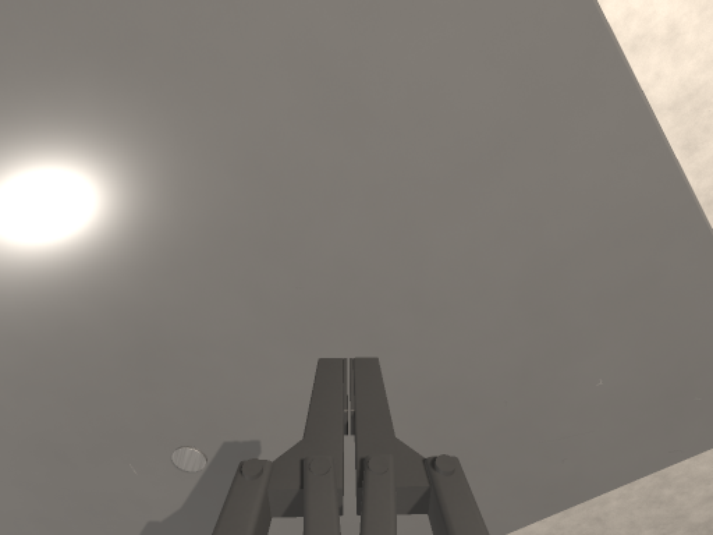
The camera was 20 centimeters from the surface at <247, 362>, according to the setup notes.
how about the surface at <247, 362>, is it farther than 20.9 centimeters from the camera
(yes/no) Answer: no
